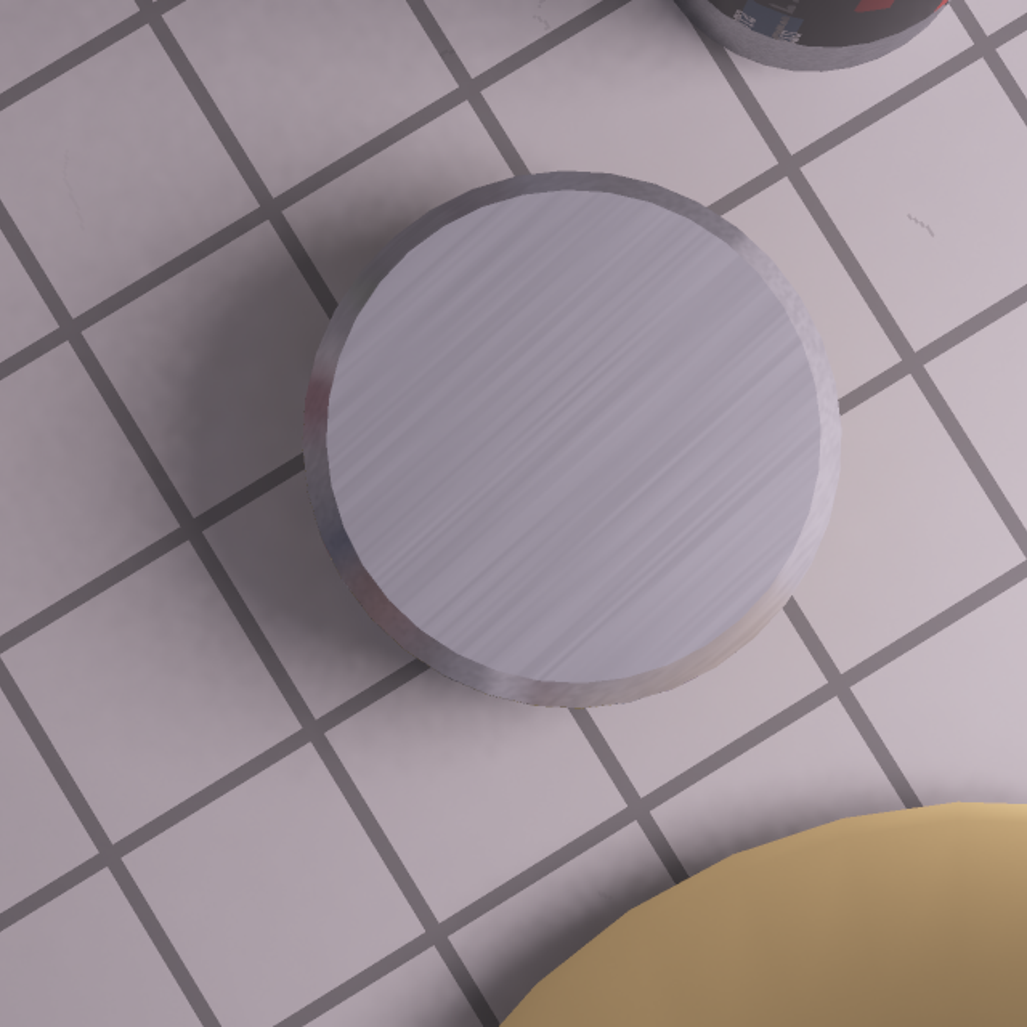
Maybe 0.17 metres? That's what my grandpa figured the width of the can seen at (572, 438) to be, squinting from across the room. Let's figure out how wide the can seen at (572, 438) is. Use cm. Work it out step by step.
Distance: about 30.7 cm
Endpoints: (332, 559), (811, 319)
Apparent size = sqrt((811 - 332)^2 + (559 - 319)^2) = 536 px
Focal length: about 1960 px
Physical size = distance * apparent size / focal length = 30.7 * 536 / 1960 = 8.4 cm
